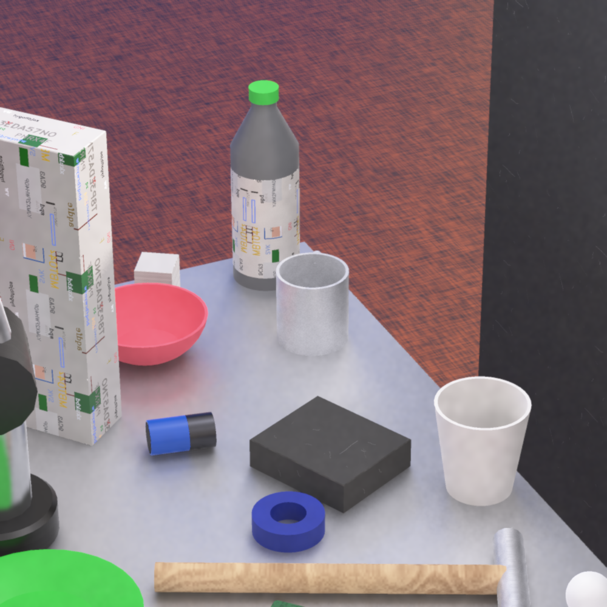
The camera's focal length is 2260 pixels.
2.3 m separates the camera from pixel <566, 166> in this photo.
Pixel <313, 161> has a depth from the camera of 3.86 m.
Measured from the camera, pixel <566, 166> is 2.3 m away.
